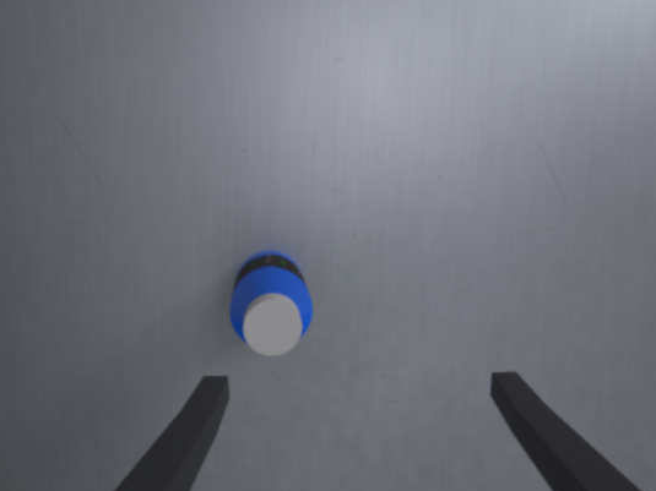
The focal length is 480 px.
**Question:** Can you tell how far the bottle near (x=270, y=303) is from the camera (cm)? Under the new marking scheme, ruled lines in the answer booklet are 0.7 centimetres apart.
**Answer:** Estimated at 24.6 centimetres.

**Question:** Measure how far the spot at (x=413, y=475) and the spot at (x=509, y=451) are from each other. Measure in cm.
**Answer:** It's about 8.1 centimetres.

